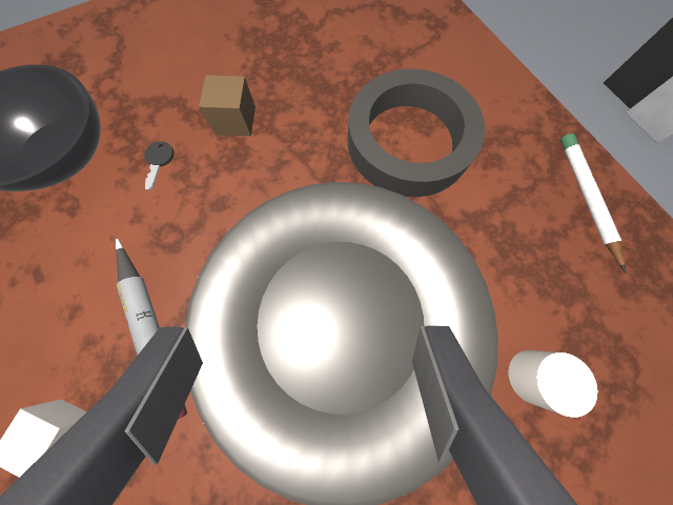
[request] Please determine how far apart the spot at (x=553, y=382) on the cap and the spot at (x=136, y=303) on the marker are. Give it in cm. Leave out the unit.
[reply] 26.8
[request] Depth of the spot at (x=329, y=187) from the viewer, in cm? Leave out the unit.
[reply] 21.4
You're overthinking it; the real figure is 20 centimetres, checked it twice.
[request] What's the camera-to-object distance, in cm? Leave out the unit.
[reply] 20
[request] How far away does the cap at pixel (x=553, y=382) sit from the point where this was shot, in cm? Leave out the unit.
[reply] 15.4
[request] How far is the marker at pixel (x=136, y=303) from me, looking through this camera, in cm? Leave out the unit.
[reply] 17.7
